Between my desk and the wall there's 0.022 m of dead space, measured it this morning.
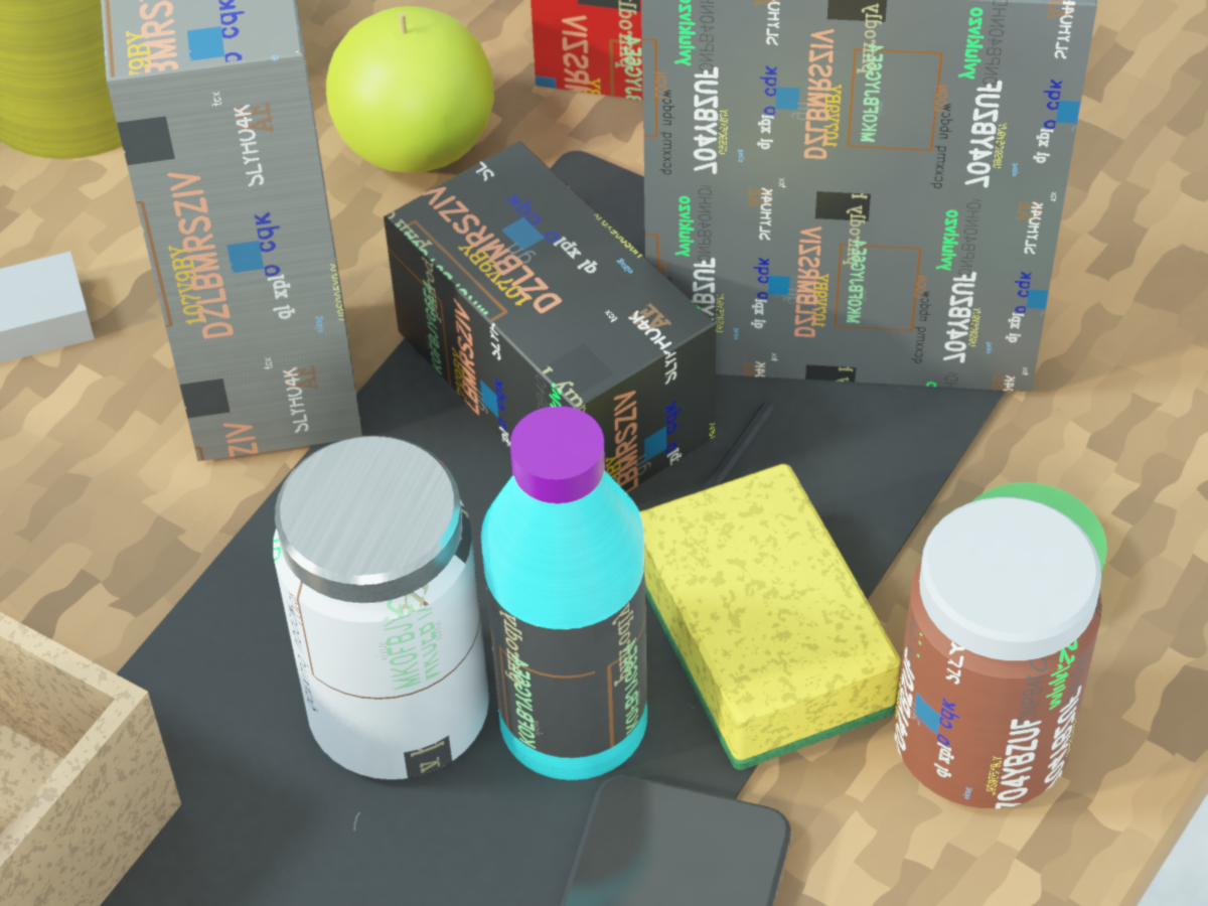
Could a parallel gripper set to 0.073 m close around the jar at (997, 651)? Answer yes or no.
yes
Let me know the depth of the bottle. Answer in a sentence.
It's roughly 0.847 m from the lens.
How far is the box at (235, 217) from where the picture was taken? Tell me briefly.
Close to 0.926 m.
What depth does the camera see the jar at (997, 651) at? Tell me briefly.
Close to 0.847 m.
